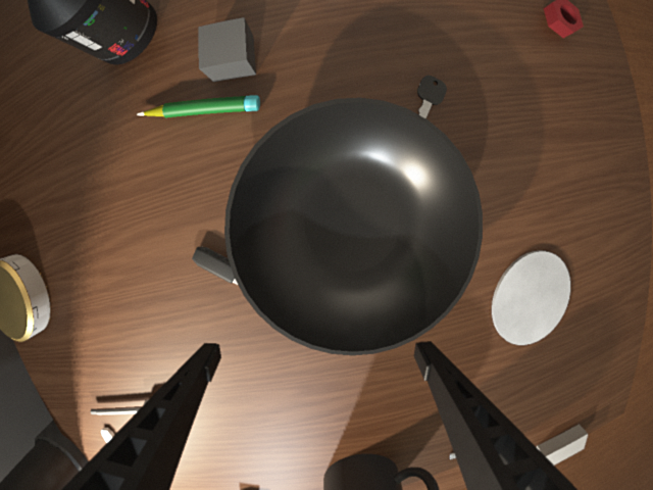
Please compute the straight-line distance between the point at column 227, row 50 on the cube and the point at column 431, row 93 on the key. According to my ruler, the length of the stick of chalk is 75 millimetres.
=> About 146 millimetres.
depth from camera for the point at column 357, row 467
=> About 267 millimetres.
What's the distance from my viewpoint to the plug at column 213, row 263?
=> About 237 millimetres.
